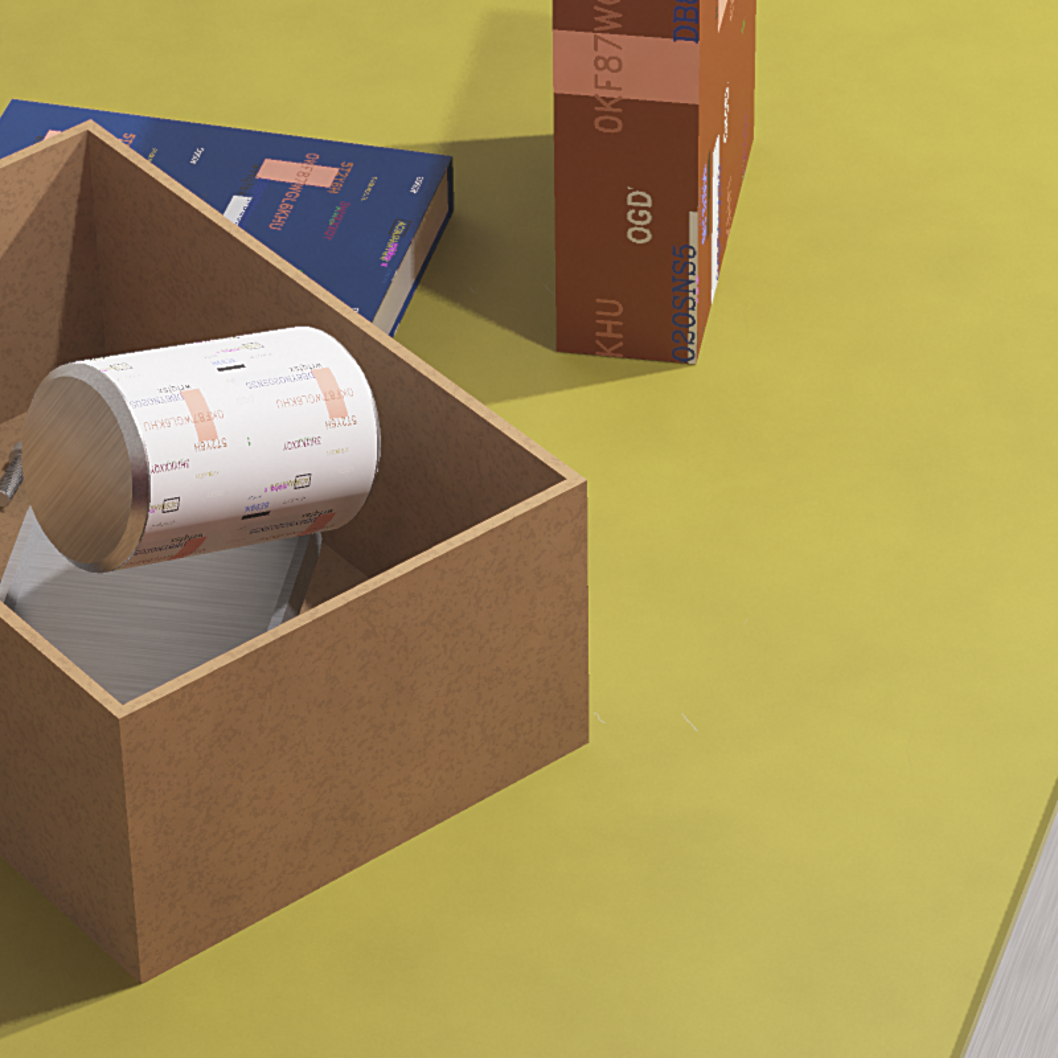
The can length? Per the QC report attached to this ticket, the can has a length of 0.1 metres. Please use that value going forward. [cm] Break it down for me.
True span ≈ 10.0 cm (given)
Answer: 10.0 cm
